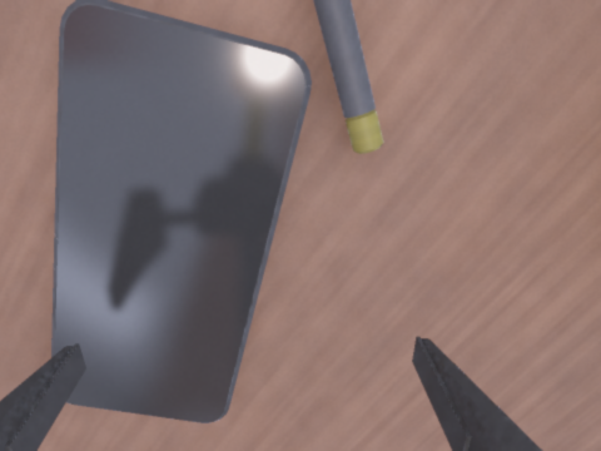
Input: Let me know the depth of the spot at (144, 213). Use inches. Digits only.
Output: 5
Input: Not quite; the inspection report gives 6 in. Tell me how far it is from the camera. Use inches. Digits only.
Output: 6
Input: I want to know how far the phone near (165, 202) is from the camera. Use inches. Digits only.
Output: 6
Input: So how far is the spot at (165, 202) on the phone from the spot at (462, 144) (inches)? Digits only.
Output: 5
